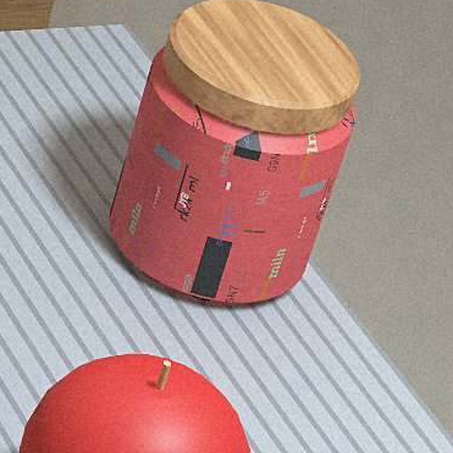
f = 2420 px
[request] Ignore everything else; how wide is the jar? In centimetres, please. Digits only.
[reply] 7.9
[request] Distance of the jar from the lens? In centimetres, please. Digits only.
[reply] 89
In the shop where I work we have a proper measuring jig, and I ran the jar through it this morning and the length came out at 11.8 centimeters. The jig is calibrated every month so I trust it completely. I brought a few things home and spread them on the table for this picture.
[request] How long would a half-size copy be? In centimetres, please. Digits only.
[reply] 5.9
